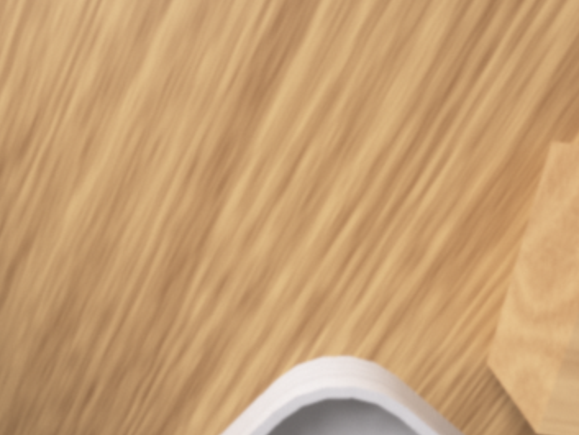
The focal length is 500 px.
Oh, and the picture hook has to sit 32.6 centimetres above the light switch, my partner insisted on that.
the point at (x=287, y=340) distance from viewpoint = 13.5 centimetres
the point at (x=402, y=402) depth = 12.1 centimetres
